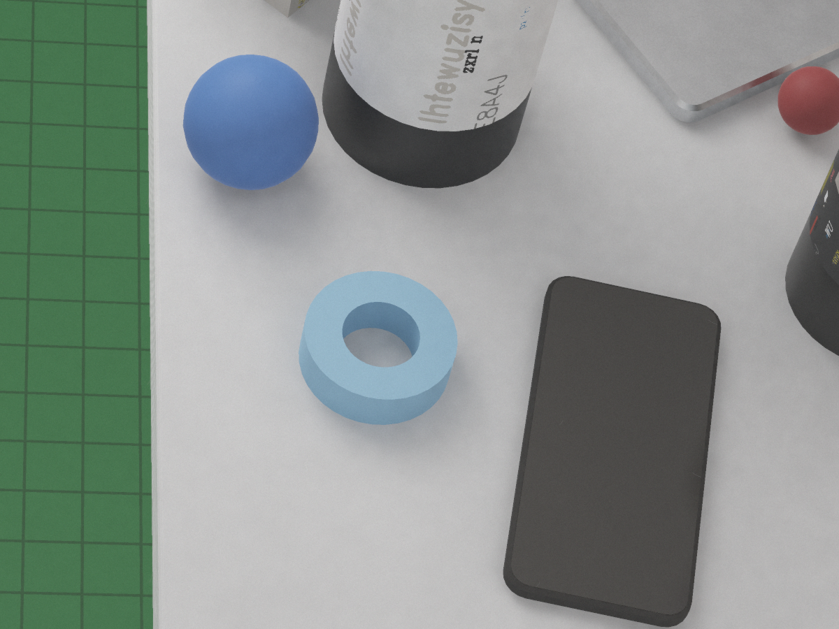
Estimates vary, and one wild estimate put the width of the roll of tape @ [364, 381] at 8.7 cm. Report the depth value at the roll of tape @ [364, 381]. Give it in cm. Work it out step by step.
True size: about 6.2 cm
Edges: (303, 325), (451, 369)
Size in the image = sqrt((451 - 303)^2 + (369 - 325)^2) = 154 px
Focal length: about 2920 px
Distance = focal length * true size / size in the image = 2920 * 6.2 / 154 = 117.6 cm
